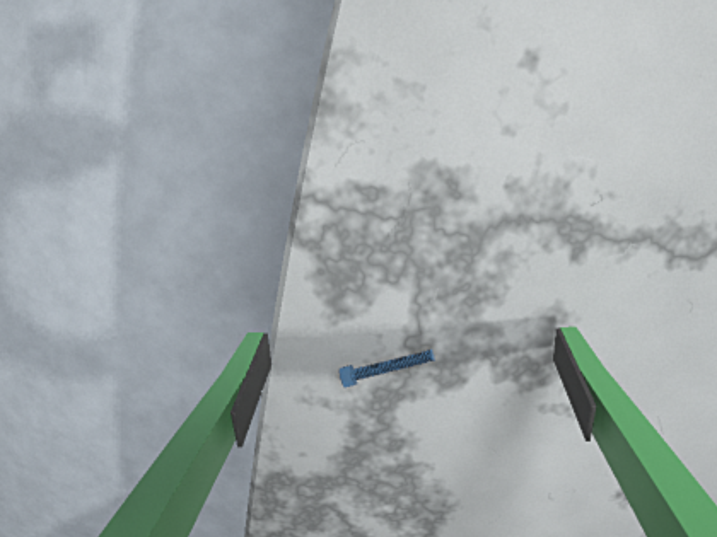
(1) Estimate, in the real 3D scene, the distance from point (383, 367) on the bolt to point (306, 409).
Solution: 34 mm
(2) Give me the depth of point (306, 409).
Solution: 201 mm
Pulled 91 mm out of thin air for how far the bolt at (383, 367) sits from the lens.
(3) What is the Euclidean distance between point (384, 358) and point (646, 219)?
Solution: 89 mm
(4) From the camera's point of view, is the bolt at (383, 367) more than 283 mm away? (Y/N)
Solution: N
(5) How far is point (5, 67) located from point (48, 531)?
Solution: 1084 mm
